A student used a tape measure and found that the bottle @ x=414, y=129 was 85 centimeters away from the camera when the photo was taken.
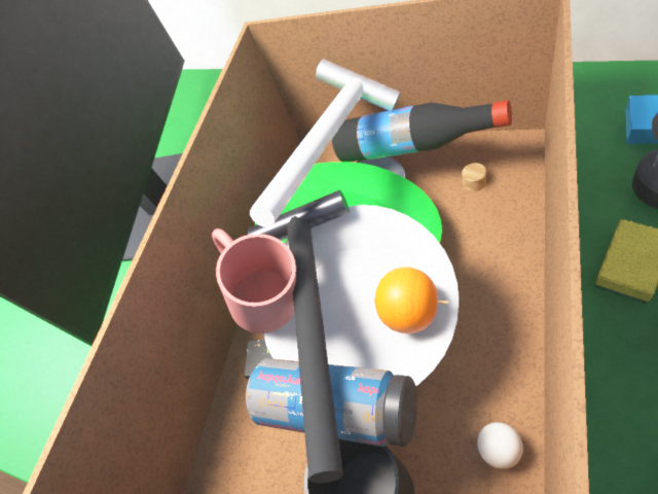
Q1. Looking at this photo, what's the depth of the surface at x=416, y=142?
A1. 86.1 centimeters

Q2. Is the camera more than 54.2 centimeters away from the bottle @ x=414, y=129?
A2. yep

